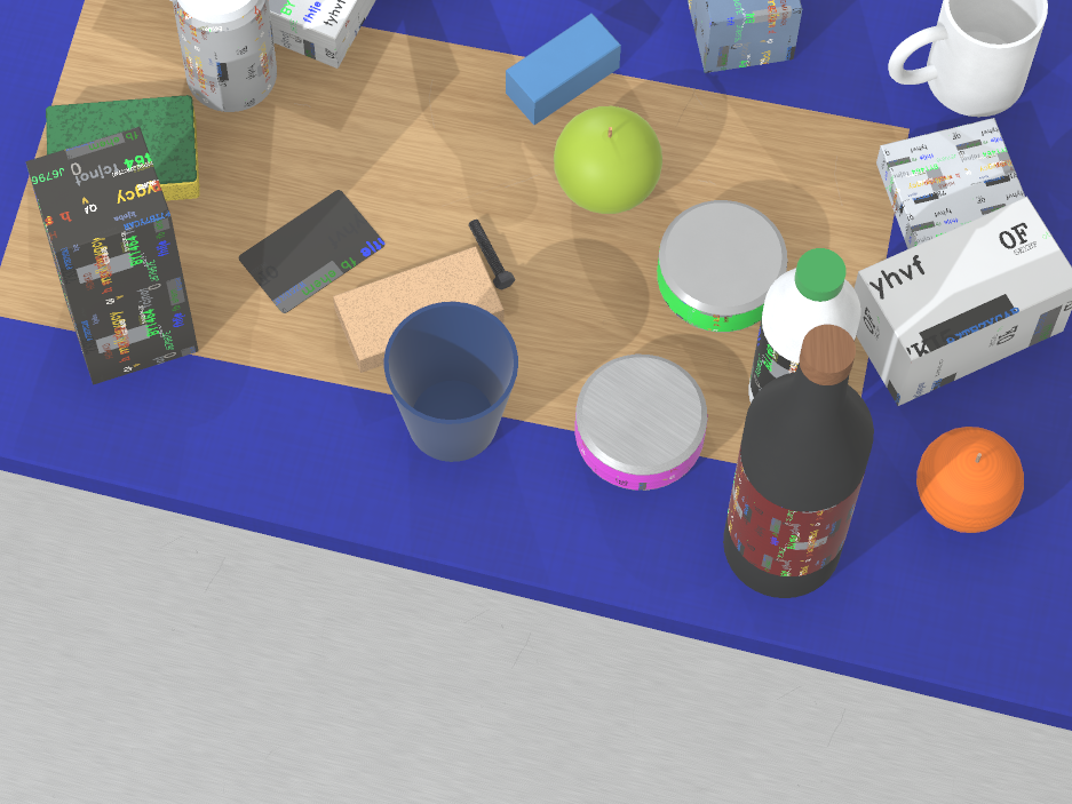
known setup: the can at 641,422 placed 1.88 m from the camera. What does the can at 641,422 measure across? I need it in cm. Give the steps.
Distance from the camera ~ 188.0 cm (your figure)
Endpoints: (576, 422), (706, 422)
Apparent size = 706 - 576 = 130 px
Focal length ~ 3080 px
Real size = distance from the camera * apparent size / focal length = 188.0 * 130 / 3080 = 7.9 cm
